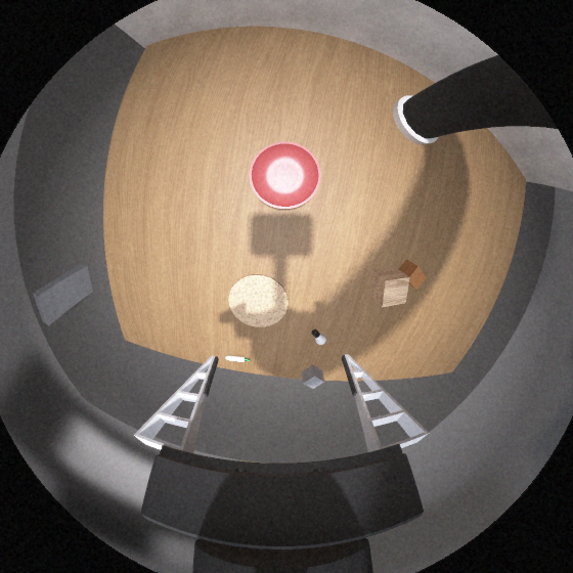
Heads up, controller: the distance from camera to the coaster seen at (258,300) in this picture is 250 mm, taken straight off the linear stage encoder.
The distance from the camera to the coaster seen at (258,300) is 250 mm.
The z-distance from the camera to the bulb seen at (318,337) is 266 mm.
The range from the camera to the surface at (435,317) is 278 mm.
